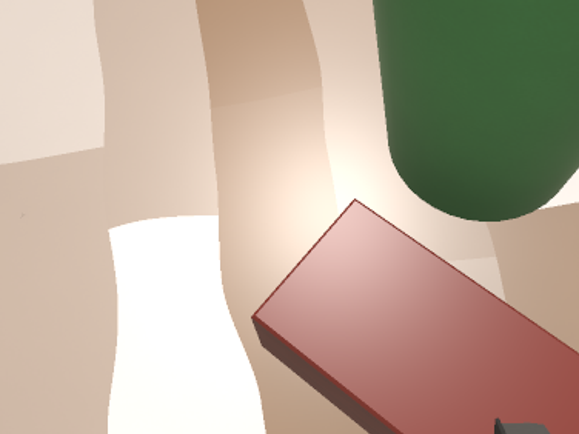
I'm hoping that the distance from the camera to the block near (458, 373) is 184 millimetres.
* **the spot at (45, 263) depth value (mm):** 203
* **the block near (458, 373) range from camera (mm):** 157
